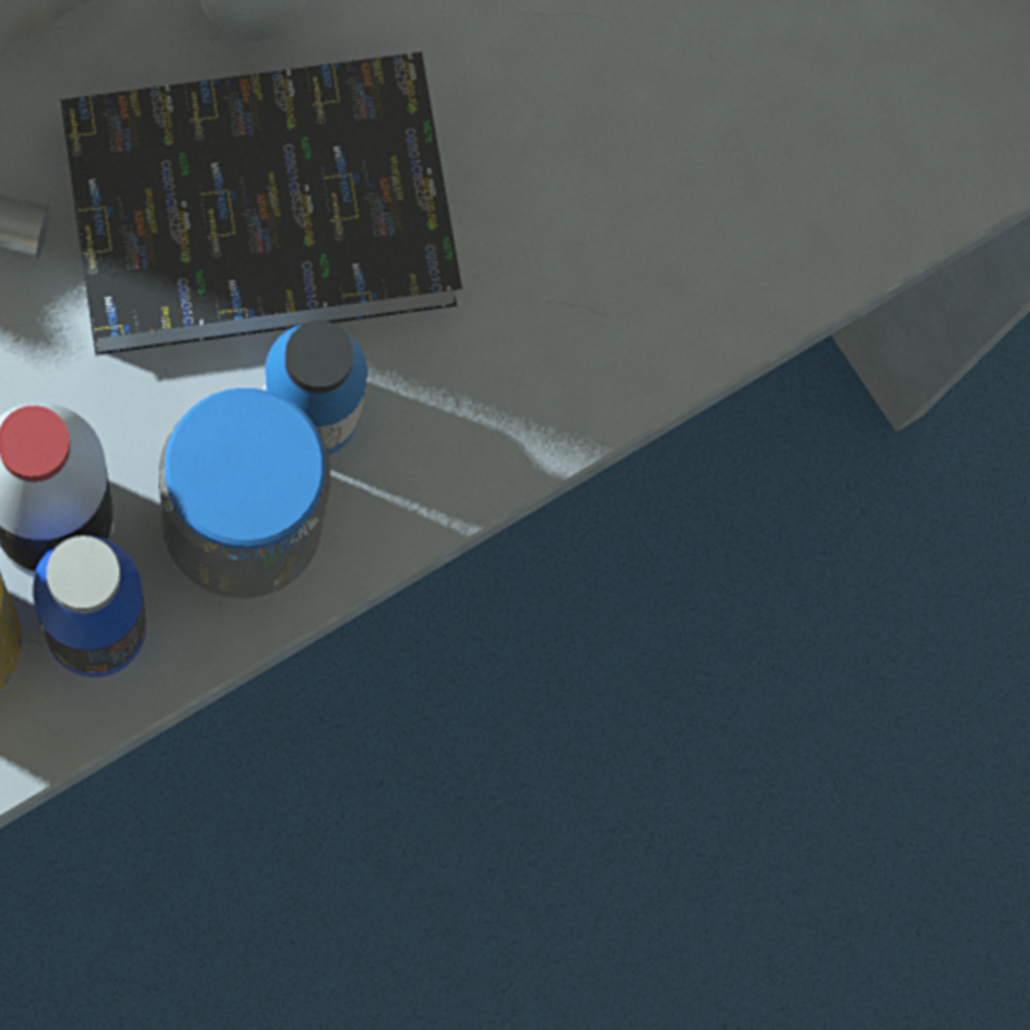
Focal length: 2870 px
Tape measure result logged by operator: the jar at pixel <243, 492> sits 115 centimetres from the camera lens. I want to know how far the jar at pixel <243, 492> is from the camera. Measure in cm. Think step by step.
Distance ≈ 115.0 cm (your figure)
There's nothing to calculate: the depth is 115.0 cm.
